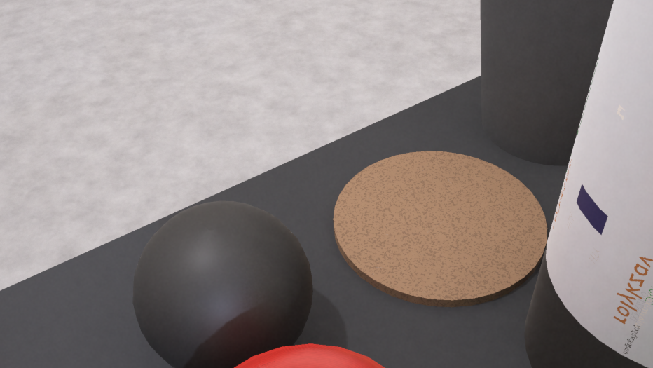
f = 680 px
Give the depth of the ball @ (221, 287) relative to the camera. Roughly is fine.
19 cm
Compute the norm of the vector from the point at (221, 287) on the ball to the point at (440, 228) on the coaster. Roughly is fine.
11 cm
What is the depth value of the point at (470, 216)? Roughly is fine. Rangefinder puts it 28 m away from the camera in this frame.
That 28 m doesn't fit this picture. I'd estimate 28 cm.
